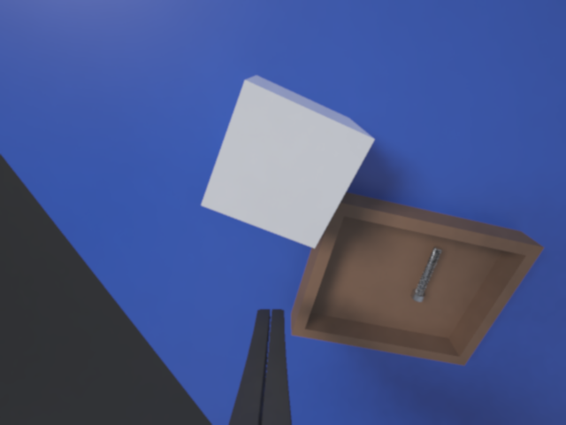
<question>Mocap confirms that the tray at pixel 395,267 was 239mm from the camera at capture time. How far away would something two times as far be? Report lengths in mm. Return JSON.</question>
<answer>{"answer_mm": 478}</answer>
